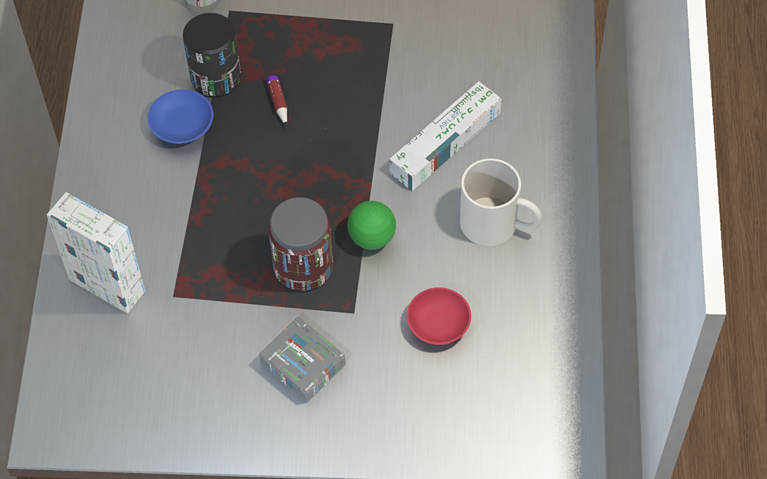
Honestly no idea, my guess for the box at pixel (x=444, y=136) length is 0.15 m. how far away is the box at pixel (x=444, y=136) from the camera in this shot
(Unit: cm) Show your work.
Actual size ≈ 19.1 cm
Edge pixels: (396, 179), (493, 93)
Size in pixels = √((493 − 396)² + (179 − 93)²) = 130 px
Focal length ≈ 1720 px
Depth = focal length × actual size ÷ size in pixels = 1720 × 19.1 ÷ 130 = 252.7 cm
